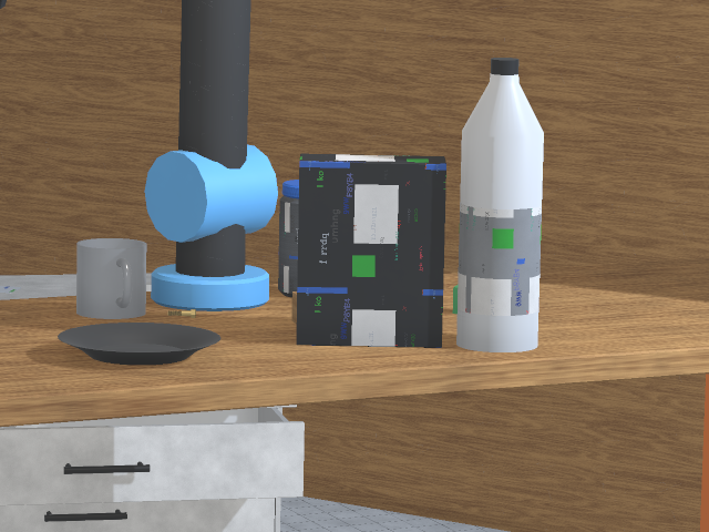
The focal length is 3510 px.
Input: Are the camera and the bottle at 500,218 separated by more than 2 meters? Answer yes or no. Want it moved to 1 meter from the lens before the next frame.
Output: yes
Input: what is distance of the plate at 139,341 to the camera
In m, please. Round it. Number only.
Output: 3.7
